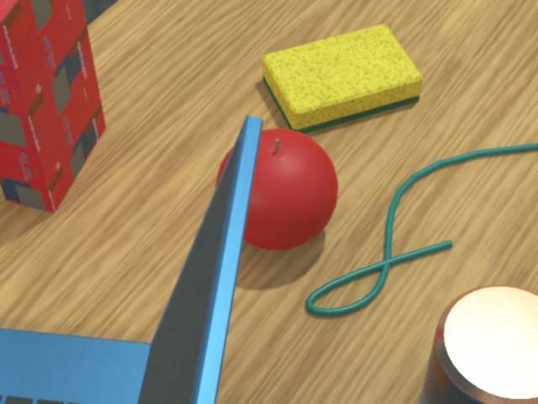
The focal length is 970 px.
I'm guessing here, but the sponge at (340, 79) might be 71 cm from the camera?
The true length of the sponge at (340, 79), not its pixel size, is 11 cm.
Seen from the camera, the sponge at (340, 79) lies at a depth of 74 cm.
